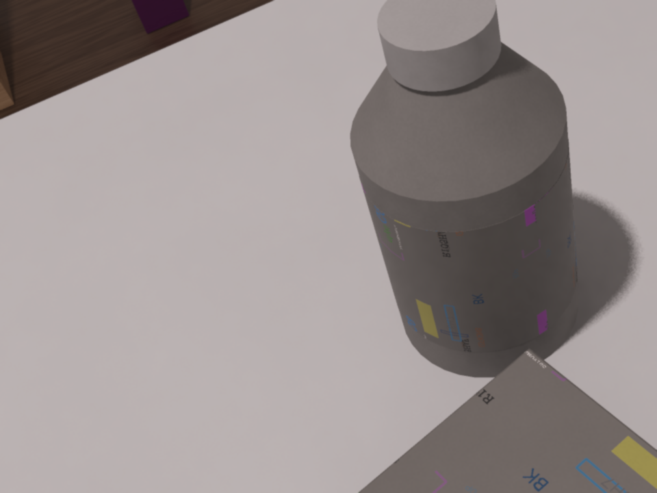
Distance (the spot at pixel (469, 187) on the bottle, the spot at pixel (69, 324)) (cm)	18.7
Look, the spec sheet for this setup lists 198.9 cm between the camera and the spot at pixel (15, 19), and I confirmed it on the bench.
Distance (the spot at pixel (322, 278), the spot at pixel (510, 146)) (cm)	12.5
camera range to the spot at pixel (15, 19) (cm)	198.9
